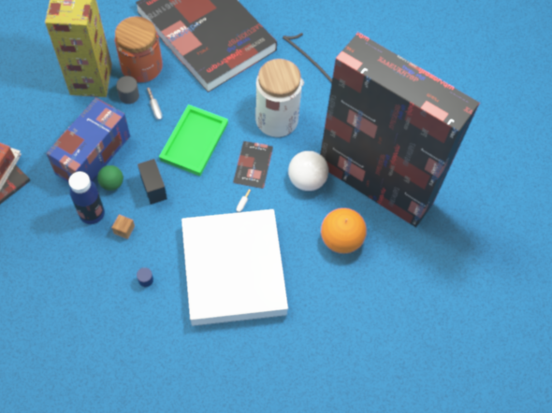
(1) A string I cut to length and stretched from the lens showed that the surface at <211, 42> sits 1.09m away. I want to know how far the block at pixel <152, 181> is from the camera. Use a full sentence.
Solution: The z-distance from the camera to the block at pixel <152, 181> is 0.98m.
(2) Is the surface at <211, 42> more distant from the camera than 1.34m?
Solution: No
